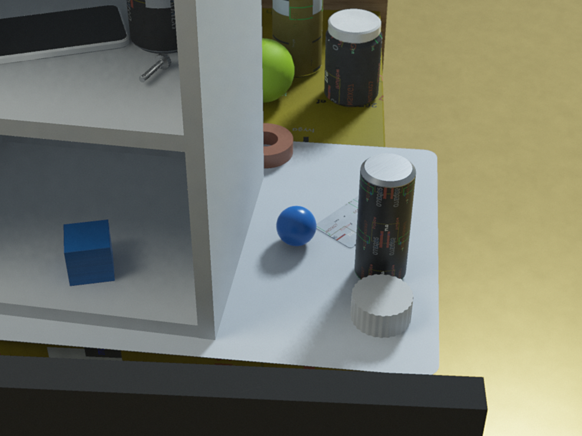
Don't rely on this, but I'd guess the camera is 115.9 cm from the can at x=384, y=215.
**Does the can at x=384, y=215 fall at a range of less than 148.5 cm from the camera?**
yes

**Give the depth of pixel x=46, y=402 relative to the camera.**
47.4 cm

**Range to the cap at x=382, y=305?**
96.3 cm

